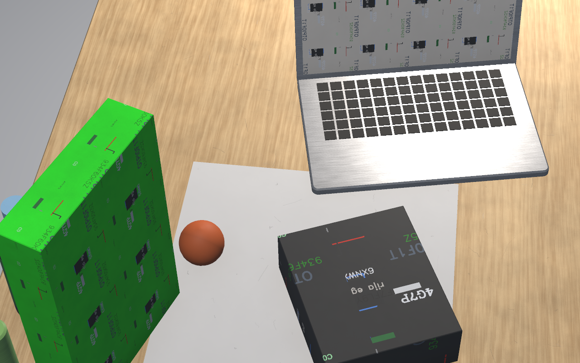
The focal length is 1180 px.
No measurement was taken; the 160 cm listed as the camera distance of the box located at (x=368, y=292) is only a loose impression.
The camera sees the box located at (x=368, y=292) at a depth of 136.3 cm.
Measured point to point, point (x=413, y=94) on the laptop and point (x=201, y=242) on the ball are 40.6 cm apart.
